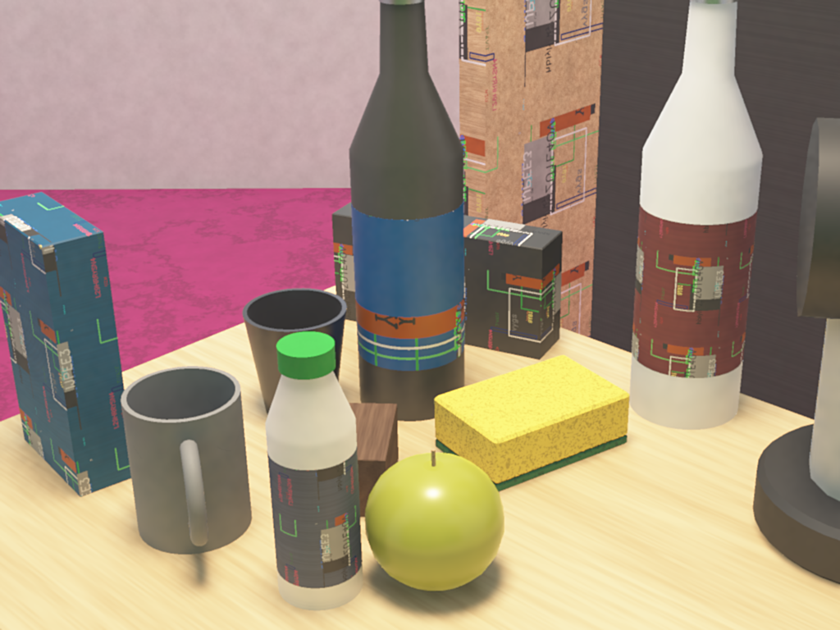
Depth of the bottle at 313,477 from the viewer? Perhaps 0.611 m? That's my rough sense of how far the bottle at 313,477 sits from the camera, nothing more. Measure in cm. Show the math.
True size ≈ 4.7 cm
Edges: (269, 473), (357, 468)
Apparent size = √((357 - 269)² + (473 - 468)²) = 88 px
Focal length ≈ 1280 px
Distance = focal length × true size / apparent size = 1280 × 4.7 / 88 = 68.4 cm
